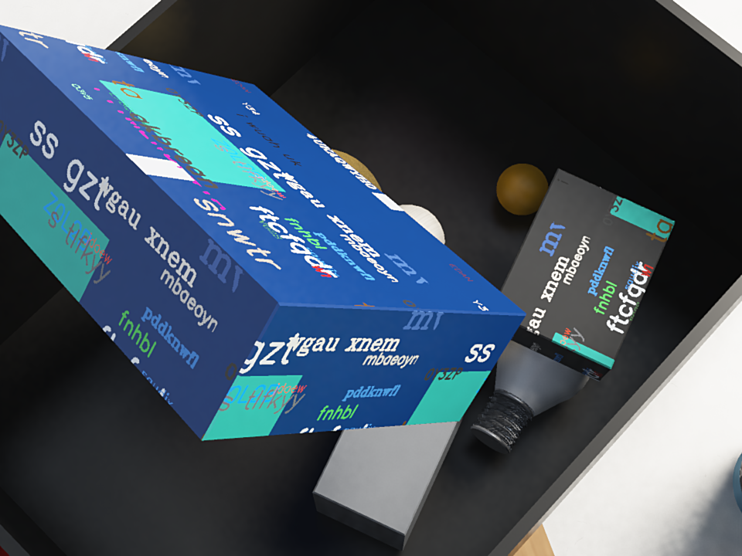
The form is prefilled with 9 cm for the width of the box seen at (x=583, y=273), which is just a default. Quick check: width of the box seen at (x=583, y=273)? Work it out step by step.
Depth ~ 67.5 cm
Opposite edges: (520, 248), (639, 302)
Span in pixels = sqrt((639 - 520)**2 + (302 - 248)**2) = 131 px
Focal length ~ 1300 px
Real span = depth * span in pixels / focal length = 67.5 * 131 / 1300 = 6.8 cm
